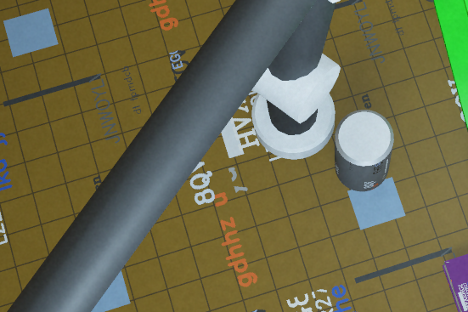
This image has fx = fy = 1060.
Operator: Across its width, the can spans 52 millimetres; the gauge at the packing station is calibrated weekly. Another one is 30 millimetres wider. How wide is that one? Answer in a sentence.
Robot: It works out to 82 millimetres.
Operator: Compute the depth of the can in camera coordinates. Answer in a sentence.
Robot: The camera is separated from the can by 969 millimetres.
